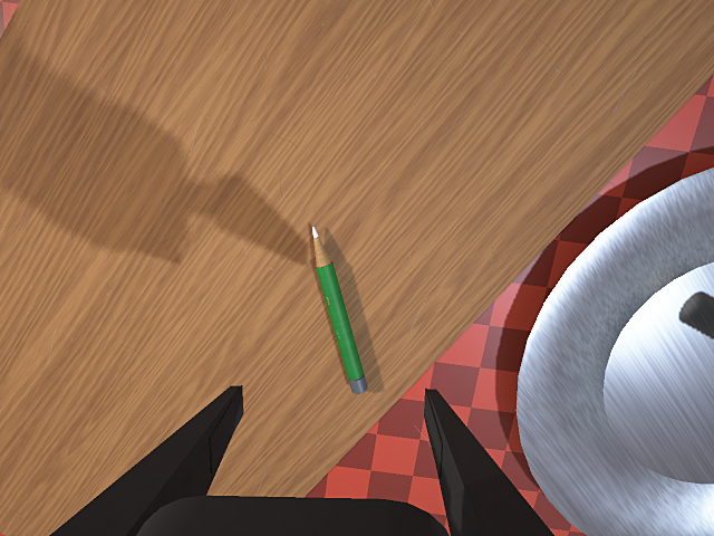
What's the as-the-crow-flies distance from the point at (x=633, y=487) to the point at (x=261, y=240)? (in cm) 26.3 cm
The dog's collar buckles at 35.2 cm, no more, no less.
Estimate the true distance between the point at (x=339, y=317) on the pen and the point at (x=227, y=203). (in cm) 8.6 cm
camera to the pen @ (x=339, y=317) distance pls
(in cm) 24.7 cm
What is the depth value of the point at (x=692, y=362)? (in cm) 25.5 cm
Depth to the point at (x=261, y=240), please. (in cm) 24.6 cm
